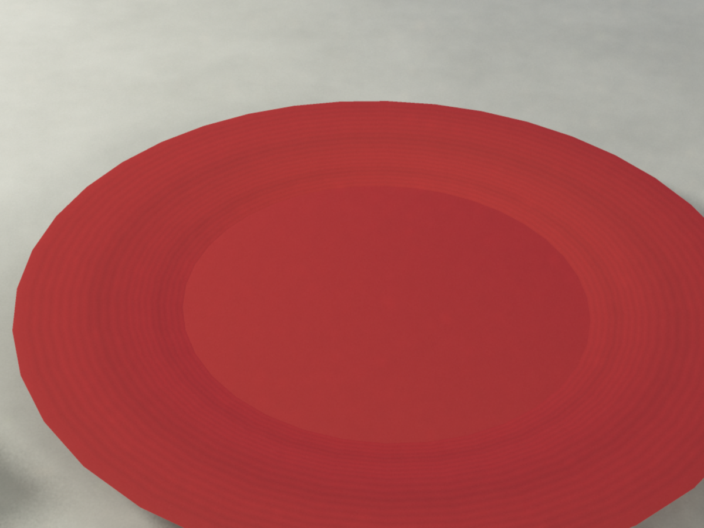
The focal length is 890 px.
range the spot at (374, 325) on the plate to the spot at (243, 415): 2.3 in.
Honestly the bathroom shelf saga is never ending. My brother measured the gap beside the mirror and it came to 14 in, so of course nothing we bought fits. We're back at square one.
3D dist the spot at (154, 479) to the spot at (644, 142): 11 in.
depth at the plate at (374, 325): 11.6 in.
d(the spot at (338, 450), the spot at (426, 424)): 1.1 in.
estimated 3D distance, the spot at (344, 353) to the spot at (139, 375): 2.5 in.
